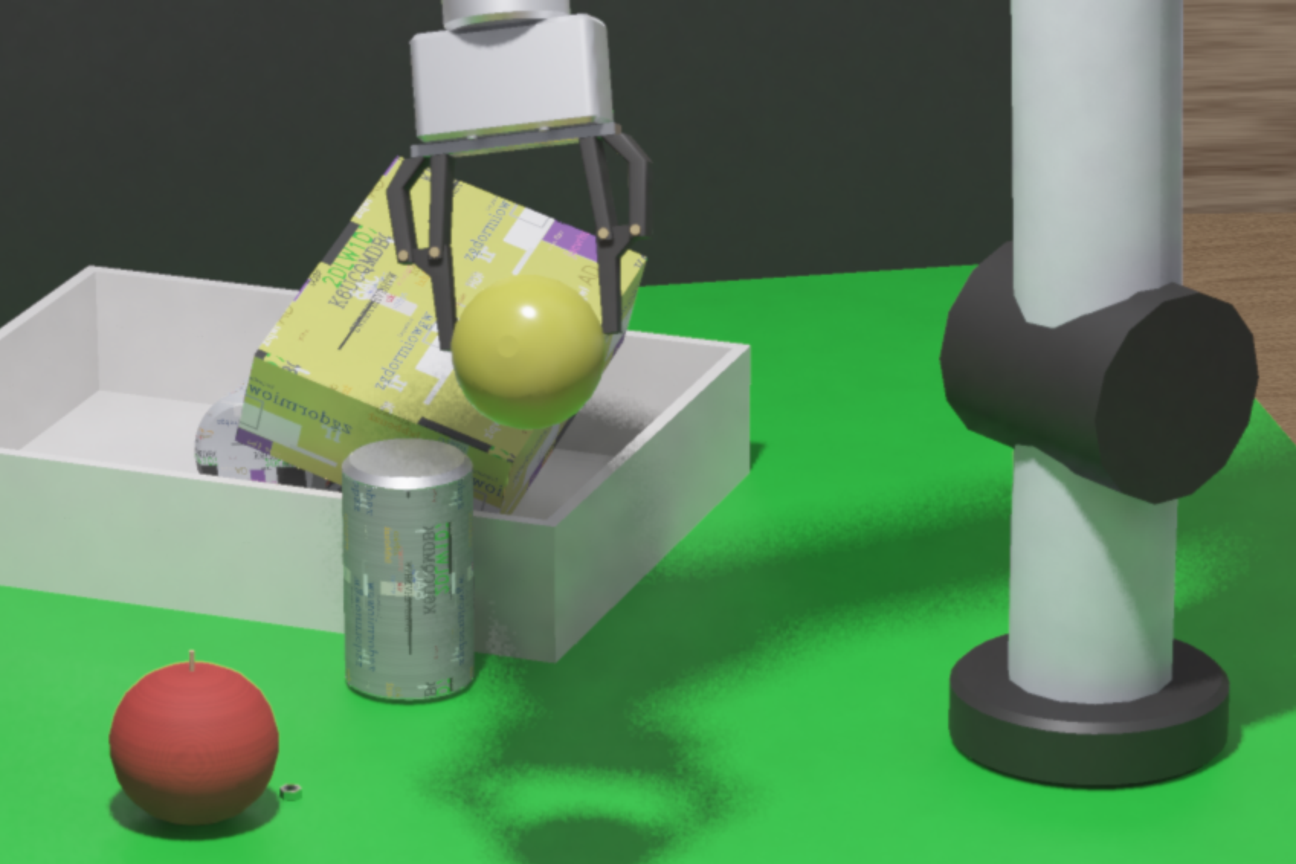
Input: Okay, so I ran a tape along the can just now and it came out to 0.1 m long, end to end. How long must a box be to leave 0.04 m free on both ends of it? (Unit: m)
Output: That would be 0.18 m.
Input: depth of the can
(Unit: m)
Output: 2.45 m.
